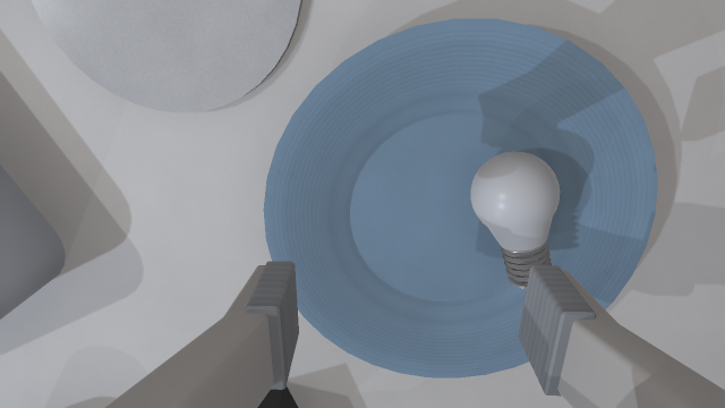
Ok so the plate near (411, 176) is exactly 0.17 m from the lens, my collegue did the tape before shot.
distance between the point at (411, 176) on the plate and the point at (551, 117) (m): 0.055
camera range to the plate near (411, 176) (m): 0.17
